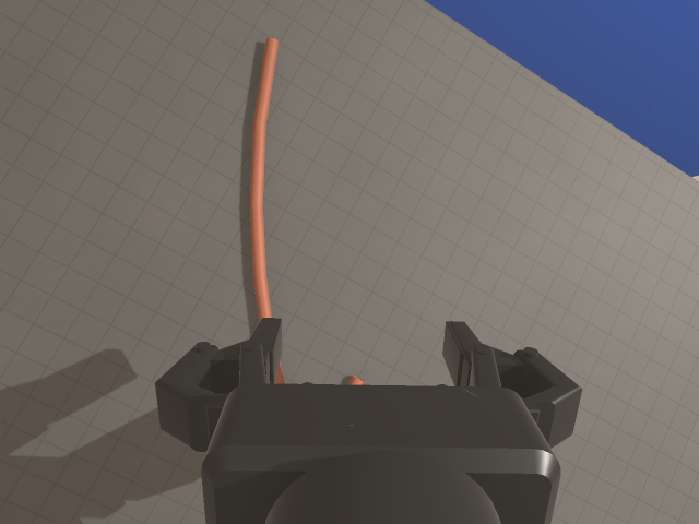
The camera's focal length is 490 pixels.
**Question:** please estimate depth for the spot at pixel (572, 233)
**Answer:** Along the camera's viewing axis, the spot at pixel (572, 233) is 26.9 cm out.

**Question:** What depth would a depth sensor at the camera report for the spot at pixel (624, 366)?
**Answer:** The spot at pixel (624, 366) sits 27.1 cm from the camera.

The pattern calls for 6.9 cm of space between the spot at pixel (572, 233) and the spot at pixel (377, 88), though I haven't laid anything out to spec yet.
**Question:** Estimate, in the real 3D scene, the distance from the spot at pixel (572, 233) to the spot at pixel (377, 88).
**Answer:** As the crow flies, the spot at pixel (572, 233) to the spot at pixel (377, 88) is 13.3 cm.

